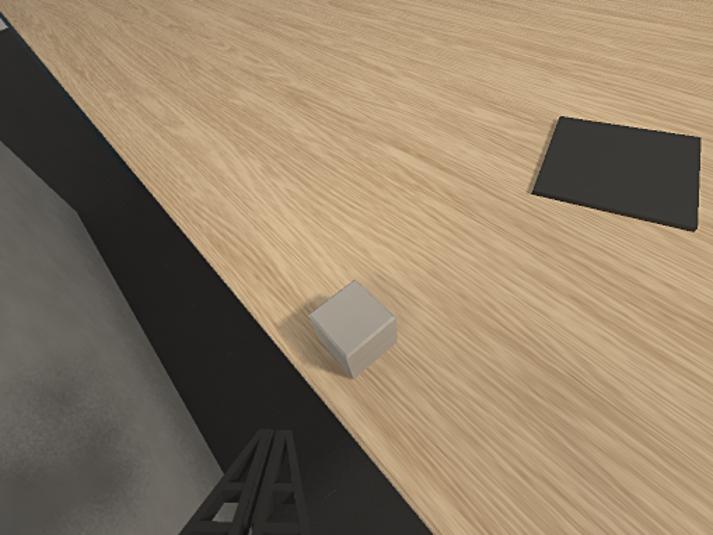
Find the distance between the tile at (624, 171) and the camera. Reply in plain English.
The tile at (624, 171) sits 25.5 cm from the camera.
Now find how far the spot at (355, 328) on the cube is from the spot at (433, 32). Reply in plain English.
Straight-line distance, the spot at (355, 328) on the cube to the spot at (433, 32): 40 cm.
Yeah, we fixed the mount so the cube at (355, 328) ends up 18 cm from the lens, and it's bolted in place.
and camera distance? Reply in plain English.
The cube at (355, 328) sits 18 cm from the camera.
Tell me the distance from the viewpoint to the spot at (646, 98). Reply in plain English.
The distance from the camera to the spot at (646, 98) is 31.1 cm.
